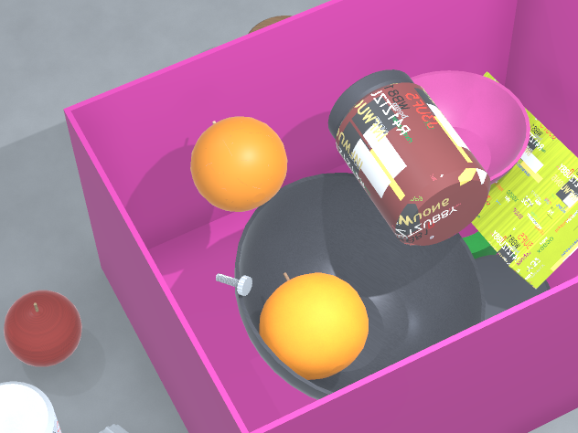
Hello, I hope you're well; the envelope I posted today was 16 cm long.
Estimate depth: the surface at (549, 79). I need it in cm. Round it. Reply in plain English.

Roughly 129 cm from the viewpoint.

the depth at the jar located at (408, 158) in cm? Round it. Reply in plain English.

Approximately 109 cm.

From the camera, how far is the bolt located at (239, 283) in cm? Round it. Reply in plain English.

110 cm or so.

